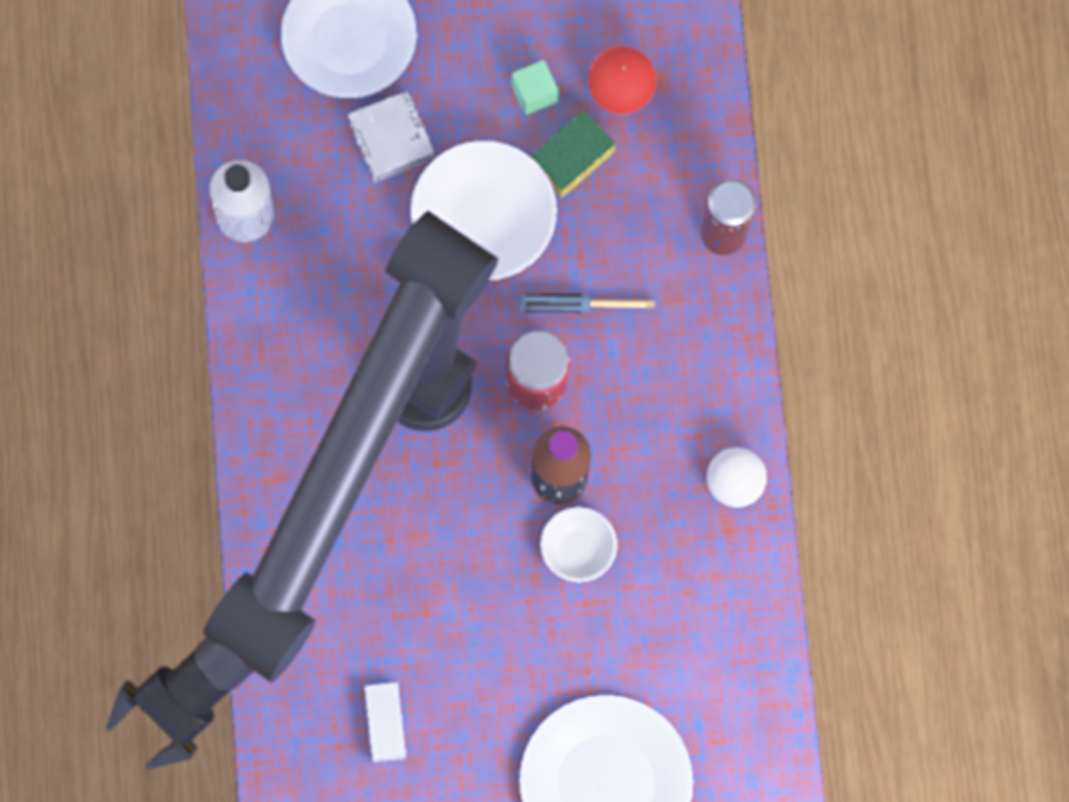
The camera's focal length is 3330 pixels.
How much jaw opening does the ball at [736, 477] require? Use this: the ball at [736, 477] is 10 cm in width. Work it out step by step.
True size ≈ 10.0 cm, as given
No estimate is needed, so the answer is 10.0 cm.
